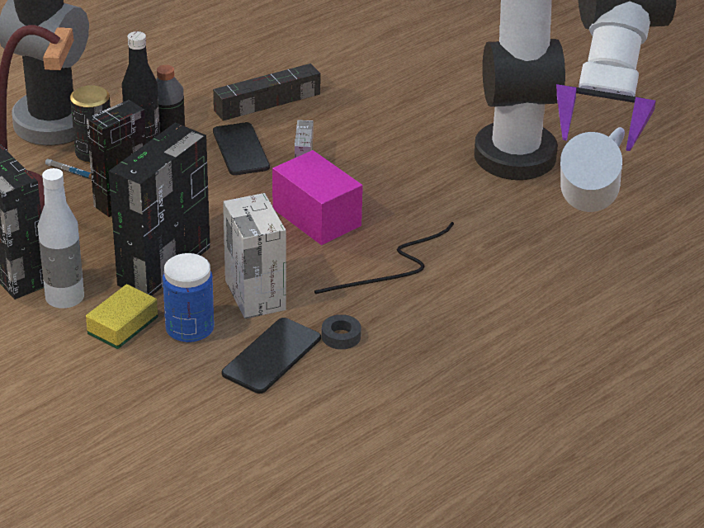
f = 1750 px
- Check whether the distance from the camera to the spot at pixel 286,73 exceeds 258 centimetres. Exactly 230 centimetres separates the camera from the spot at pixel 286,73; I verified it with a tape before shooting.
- No.
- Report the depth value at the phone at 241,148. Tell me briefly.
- That's 221 centimetres.
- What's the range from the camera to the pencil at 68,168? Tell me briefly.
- Depth: 216 centimetres.
